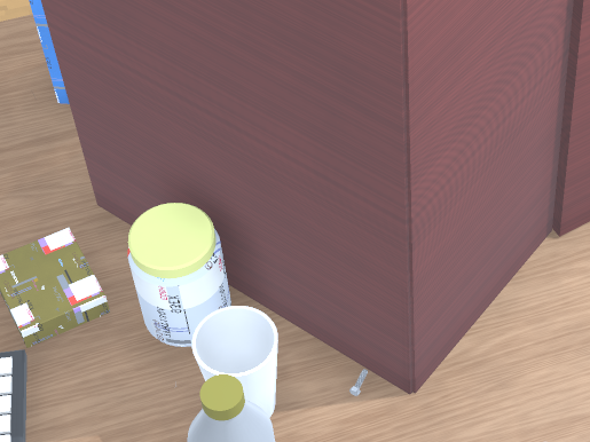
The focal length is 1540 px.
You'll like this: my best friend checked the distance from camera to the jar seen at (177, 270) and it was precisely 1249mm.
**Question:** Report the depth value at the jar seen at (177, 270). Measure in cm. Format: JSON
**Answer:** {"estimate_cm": 124.9}

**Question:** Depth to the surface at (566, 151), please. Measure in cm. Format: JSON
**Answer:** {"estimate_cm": 128.7}

